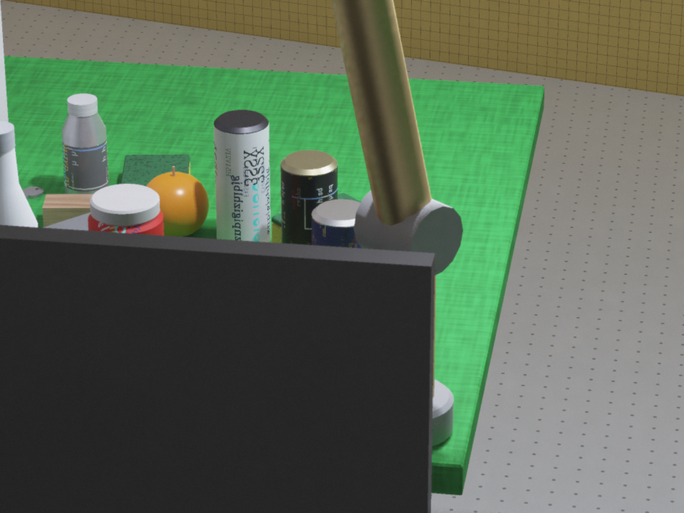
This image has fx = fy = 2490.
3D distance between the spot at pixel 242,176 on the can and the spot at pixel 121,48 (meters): 3.12
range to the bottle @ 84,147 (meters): 2.51
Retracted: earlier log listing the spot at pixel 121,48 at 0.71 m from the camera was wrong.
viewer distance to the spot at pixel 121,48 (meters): 5.47
